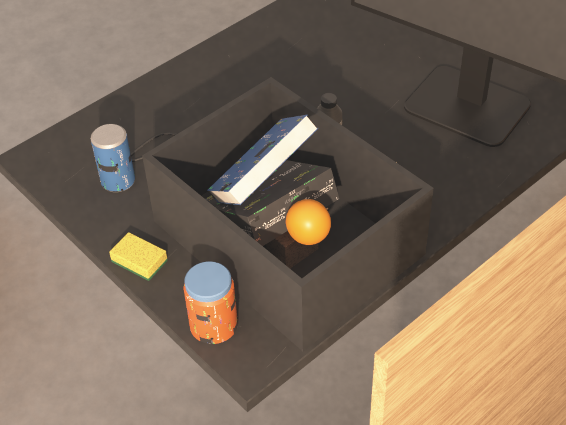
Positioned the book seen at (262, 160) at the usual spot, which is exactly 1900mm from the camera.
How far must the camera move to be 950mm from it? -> 950mm
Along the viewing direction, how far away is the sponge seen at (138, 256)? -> 2058mm
